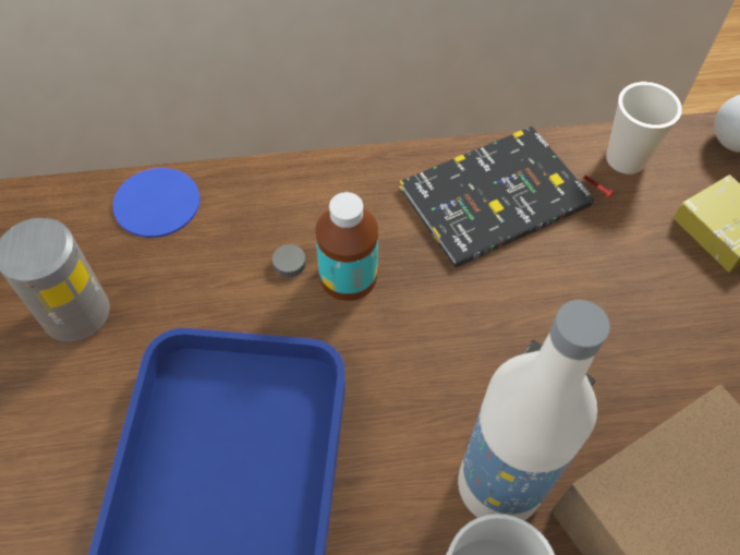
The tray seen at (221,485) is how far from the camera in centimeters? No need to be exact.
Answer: Approximately 68 centimeters.
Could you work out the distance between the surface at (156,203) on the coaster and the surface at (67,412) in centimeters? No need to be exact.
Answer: Straight line: 25 centimeters.
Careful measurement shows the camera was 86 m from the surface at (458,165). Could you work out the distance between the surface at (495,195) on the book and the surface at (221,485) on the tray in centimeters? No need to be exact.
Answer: Roughly 42 centimeters.
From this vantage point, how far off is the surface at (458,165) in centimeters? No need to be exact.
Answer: About 86 centimeters, going by the photo. Is 86 m a typo?
